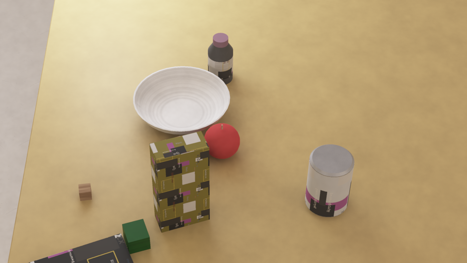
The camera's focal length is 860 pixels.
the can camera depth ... 1.39 m
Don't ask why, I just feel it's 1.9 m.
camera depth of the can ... 1.39 m
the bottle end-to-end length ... 0.09 m
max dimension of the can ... 0.13 m
